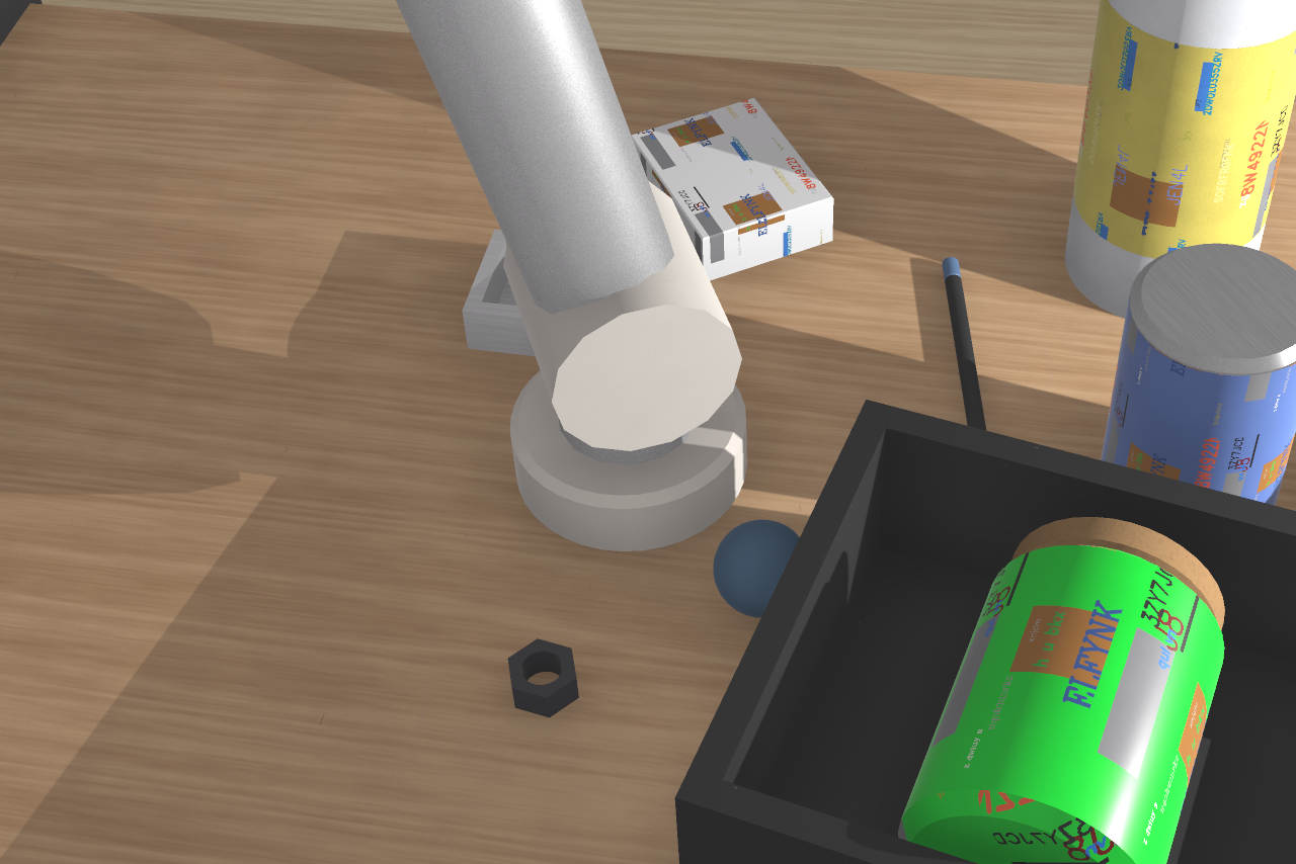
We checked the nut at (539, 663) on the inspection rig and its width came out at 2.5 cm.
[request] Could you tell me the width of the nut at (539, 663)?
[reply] 2.5 cm
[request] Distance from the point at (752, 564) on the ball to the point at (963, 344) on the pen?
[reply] about 18 cm
